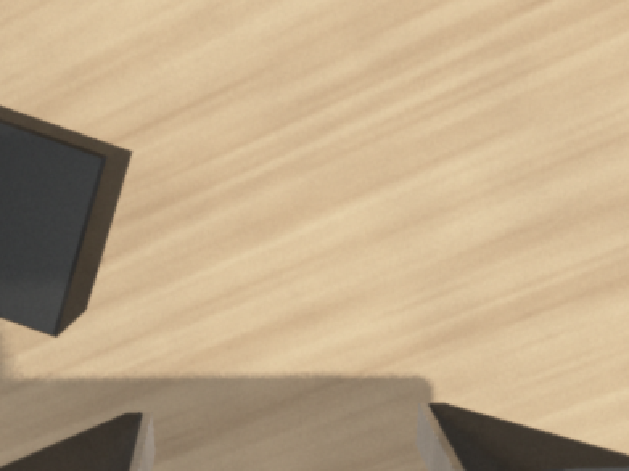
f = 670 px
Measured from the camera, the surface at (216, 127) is 16.2 centimeters away.
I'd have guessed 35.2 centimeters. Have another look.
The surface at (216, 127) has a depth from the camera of 16.2 centimeters.
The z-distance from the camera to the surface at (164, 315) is 16.9 centimeters.
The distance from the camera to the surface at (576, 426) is 17.7 centimeters.
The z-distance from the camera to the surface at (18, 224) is 14 centimeters.
